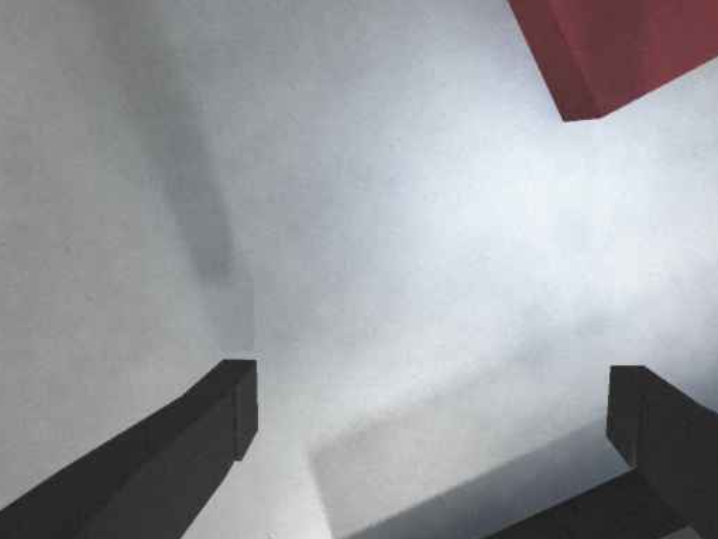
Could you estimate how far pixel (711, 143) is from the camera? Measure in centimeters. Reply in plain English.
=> I'd say 16.5cm.
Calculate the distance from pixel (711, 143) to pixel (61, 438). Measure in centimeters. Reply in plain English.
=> The distance is about 21.6cm.
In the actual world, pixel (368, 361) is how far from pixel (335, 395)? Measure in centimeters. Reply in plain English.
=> Close to 1.5cm.
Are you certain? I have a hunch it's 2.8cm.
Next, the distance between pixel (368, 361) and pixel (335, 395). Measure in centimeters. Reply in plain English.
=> I'd say 1.5cm.
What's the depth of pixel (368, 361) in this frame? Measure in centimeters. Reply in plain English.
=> 18.1cm.
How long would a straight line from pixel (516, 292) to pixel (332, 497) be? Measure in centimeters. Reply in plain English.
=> Around 8.8cm, point to point.
